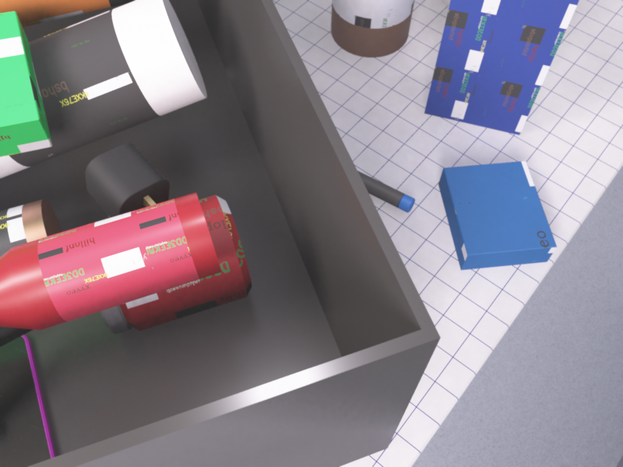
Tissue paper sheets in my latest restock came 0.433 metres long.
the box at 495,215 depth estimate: 0.55 metres
